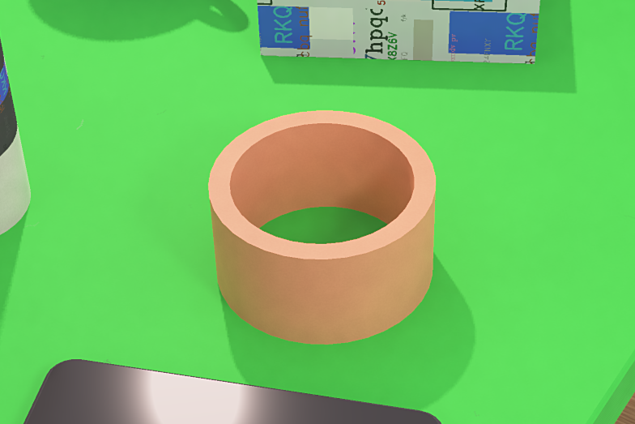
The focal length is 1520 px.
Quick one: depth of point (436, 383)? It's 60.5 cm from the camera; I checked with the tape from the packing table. 60.5 cm
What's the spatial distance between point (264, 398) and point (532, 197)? 17.1 cm
